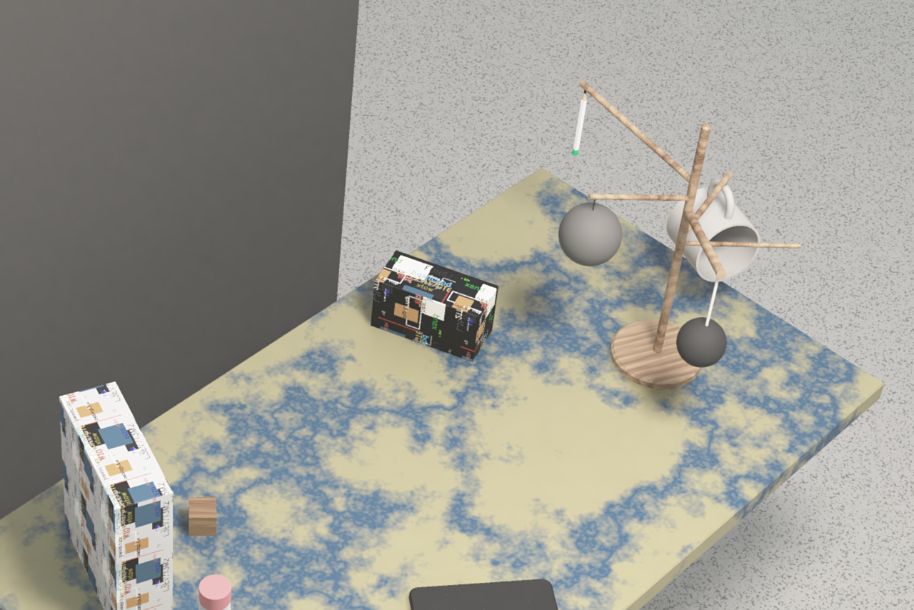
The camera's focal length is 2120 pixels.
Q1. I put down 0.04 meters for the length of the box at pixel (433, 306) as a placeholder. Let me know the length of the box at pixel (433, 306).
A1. I make the box at pixel (433, 306) about 0.15 meters.

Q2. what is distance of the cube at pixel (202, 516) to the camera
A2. It's about 2.31 meters away.

